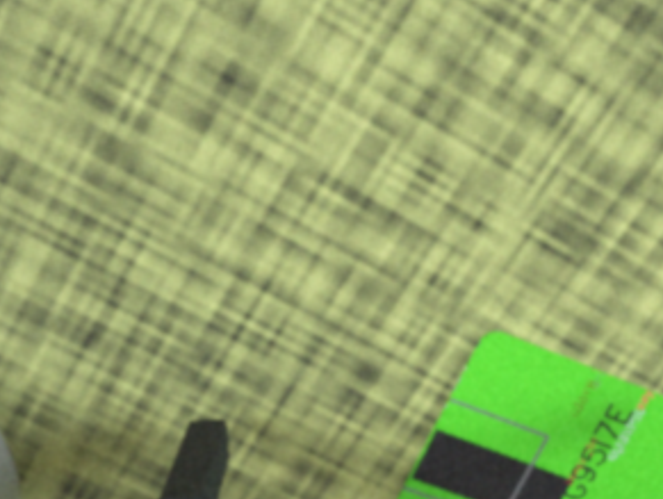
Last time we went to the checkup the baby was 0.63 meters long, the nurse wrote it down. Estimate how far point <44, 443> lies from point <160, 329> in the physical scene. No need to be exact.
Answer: ~0.03 meters
